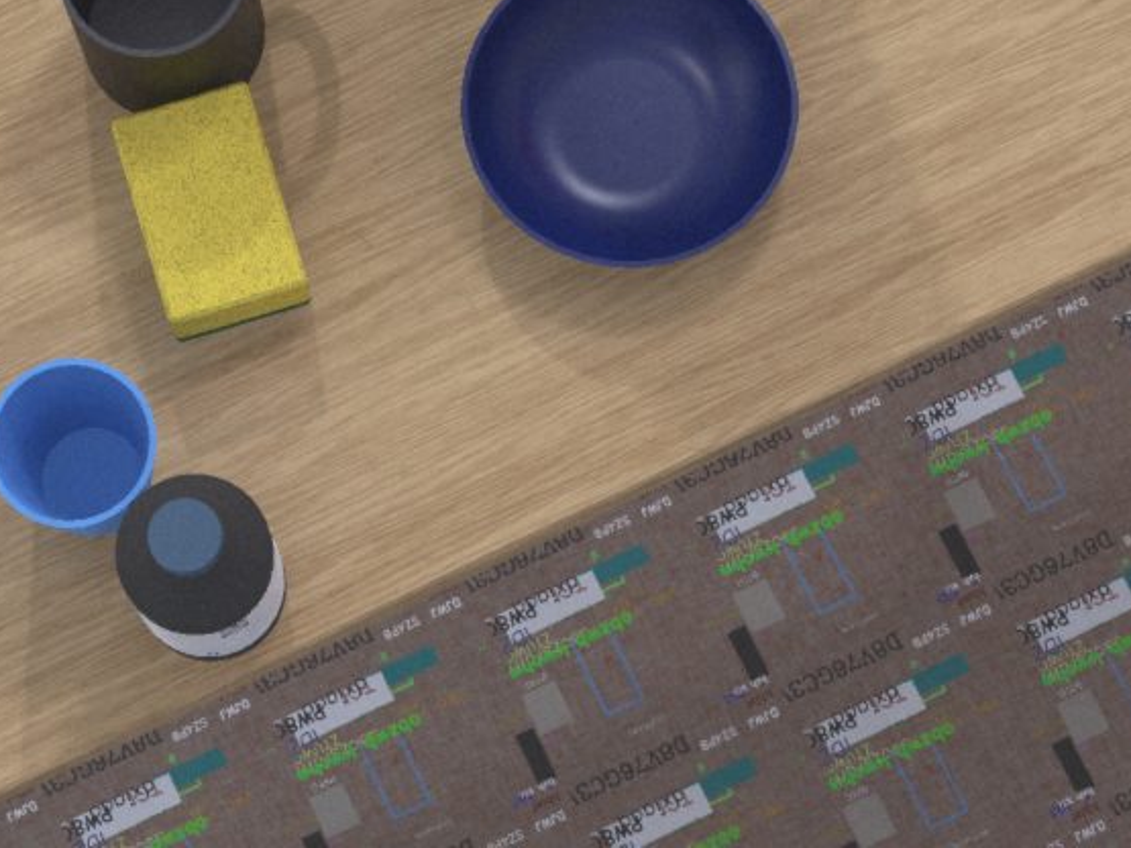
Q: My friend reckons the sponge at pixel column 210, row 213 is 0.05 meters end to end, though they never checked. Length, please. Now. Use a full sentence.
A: The longest visible dimension of the sponge at pixel column 210, row 213 is 0.1 meters.
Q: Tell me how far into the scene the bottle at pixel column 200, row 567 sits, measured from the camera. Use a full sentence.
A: Measured from the camera, the bottle at pixel column 200, row 567 is 1.46 meters away.
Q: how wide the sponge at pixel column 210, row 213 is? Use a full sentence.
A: In reality, the sponge at pixel column 210, row 213 is 0.06 meters wide.
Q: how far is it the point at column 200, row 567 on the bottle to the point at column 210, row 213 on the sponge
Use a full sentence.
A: Going straight from the point at column 200, row 567 on the bottle to the point at column 210, row 213 on the sponge covers 0.2 meters.
